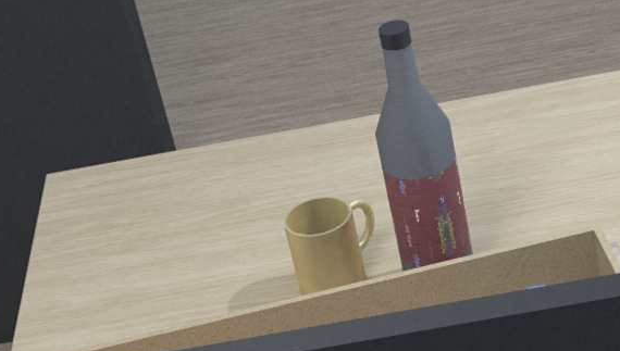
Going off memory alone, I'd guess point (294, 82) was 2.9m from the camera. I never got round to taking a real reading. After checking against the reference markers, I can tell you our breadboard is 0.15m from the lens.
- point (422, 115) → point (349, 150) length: 0.4m.
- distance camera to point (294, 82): 3.64m.
